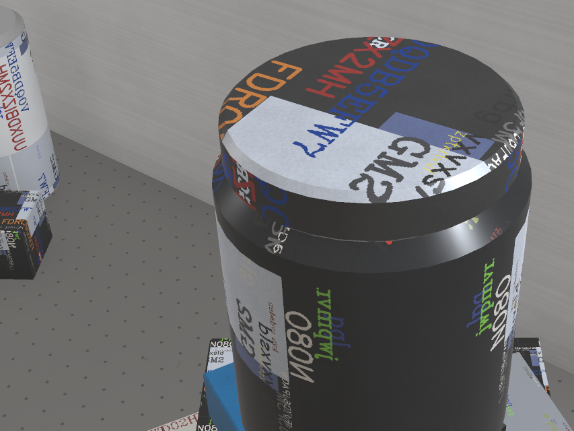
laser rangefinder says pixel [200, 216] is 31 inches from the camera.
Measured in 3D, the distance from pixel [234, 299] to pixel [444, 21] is 11.1 inches.
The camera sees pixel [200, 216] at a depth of 31 inches.
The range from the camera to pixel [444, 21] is 22 inches.
